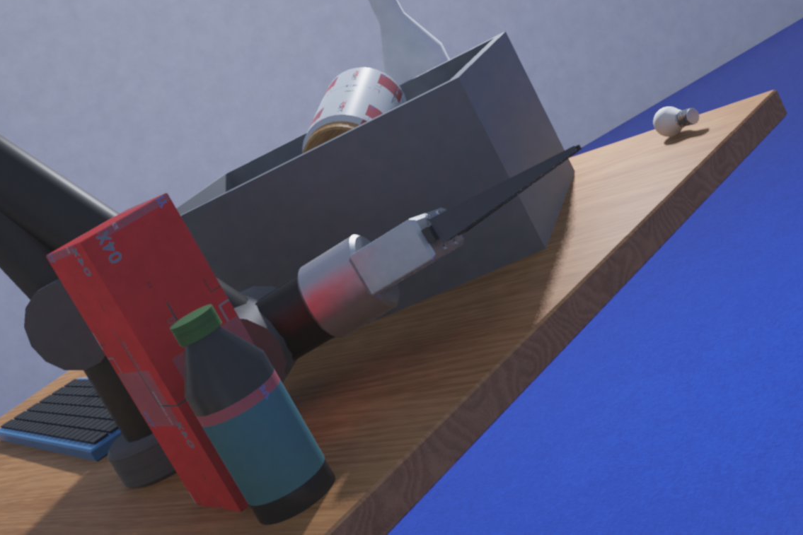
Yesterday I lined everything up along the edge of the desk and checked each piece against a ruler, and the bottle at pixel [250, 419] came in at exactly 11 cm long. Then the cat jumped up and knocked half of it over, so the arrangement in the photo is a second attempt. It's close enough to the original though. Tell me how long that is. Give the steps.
Real size ≈ 11.0 cm (given)
No estimate is needed, so the answer is 11.0 cm.
